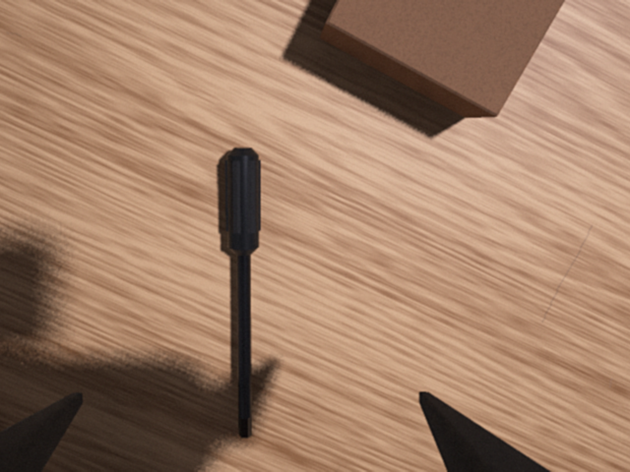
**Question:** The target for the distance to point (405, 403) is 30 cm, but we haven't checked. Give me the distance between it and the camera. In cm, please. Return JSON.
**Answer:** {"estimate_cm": 25.7}

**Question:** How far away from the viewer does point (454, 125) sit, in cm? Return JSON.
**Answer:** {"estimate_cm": 23.3}

